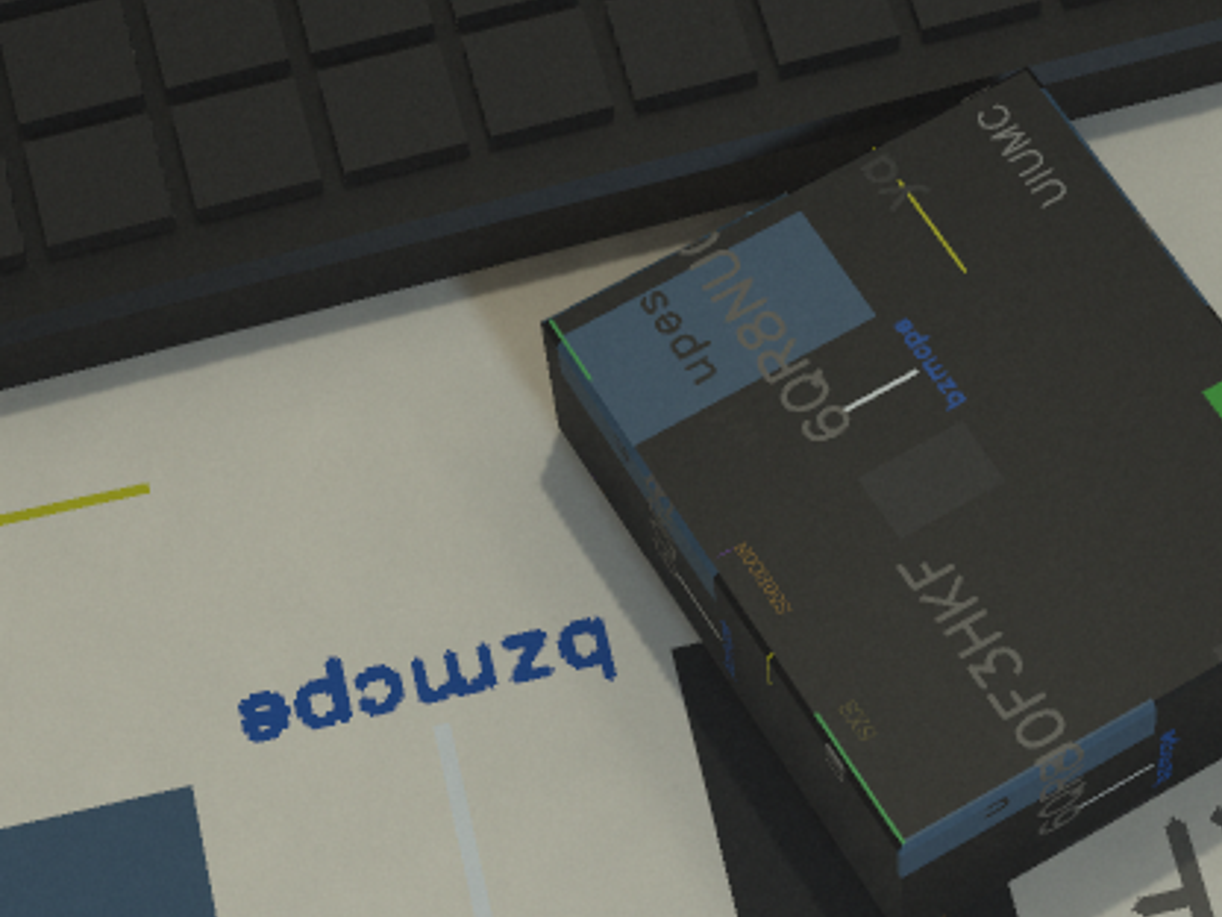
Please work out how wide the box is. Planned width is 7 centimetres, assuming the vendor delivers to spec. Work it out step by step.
Distance ≈ 51.2 cm
Endpoints: (713, 659), (1219, 321)
Apparent size = √((1219 - 713)² + (659 - 321)²) = 609 px
Focal length ≈ 4230 px
Real size = distance · apparent size / focal length = 51.2 · 609 / 4230 = 7.4 cm
